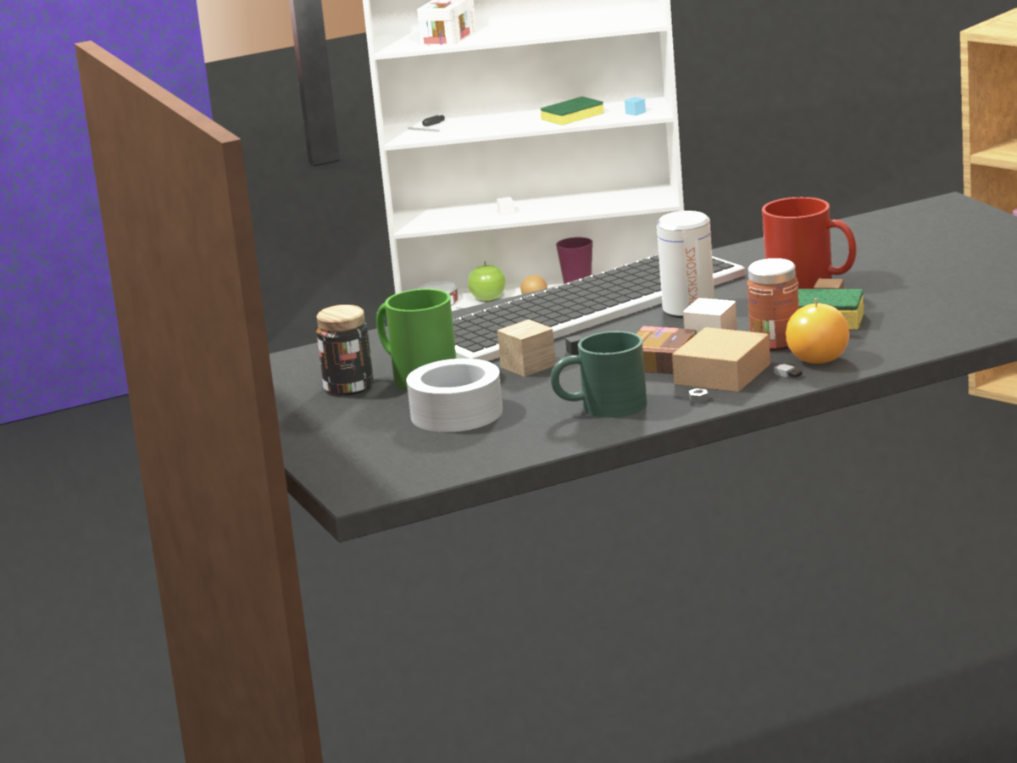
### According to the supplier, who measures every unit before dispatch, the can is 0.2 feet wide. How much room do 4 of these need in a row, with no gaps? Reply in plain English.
That comes to 0.8 feet.

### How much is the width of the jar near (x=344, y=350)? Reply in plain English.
The width across the jar near (x=344, y=350) works out to 0.2 feet.

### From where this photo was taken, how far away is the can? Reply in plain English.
The can sits 9.5 feet from the camera.

